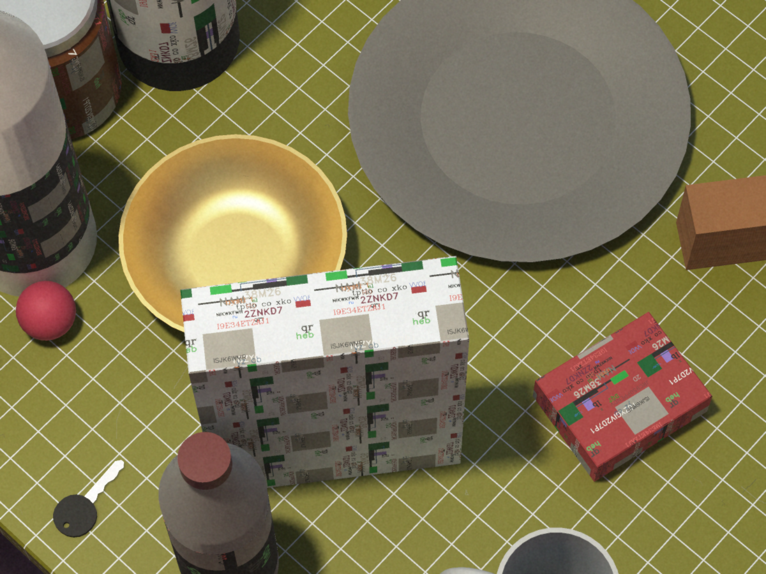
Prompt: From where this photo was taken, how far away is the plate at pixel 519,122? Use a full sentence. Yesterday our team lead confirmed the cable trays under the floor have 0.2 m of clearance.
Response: The depth of the plate at pixel 519,122 is 1.56 m.

